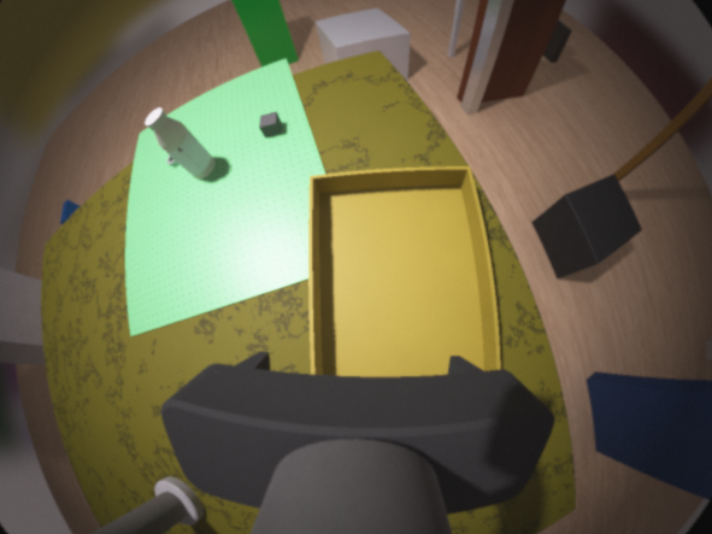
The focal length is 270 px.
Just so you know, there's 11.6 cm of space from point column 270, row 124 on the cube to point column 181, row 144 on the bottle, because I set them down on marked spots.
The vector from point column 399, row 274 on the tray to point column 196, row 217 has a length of 26.2 cm.
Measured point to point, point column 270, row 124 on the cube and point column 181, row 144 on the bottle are 11.6 cm apart.
